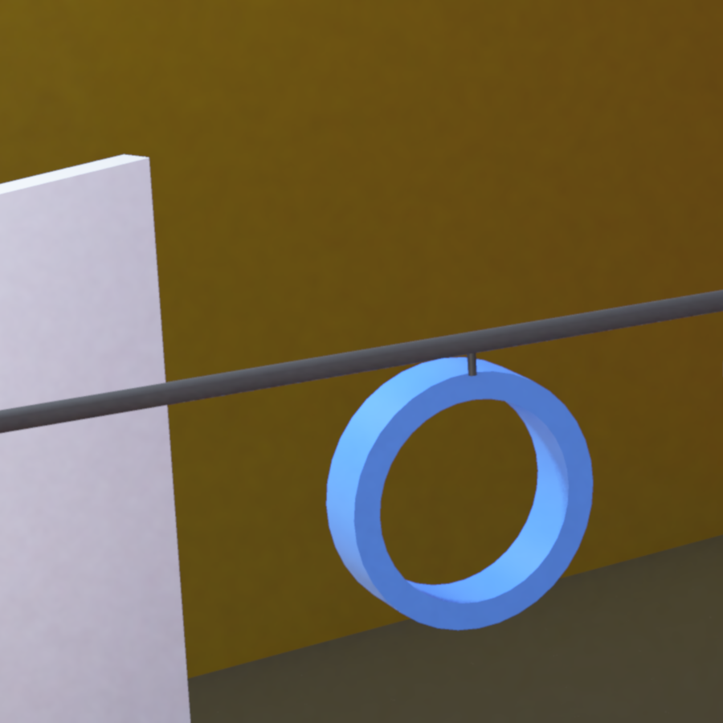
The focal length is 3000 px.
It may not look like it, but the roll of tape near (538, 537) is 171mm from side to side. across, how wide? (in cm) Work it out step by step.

Actual span ≈ 17.1 cm (your figure)
There's nothing to calculate: the width is 17.1 cm.
